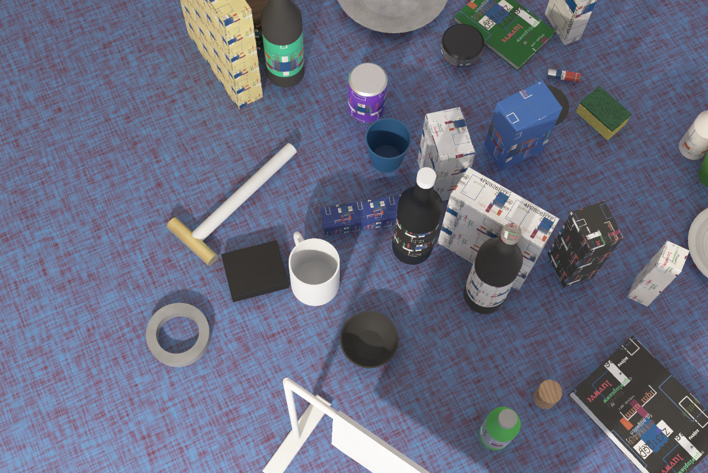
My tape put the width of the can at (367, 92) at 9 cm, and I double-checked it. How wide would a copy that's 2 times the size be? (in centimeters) 18 cm.
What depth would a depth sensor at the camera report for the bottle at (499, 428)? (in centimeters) Approximately 196 cm.
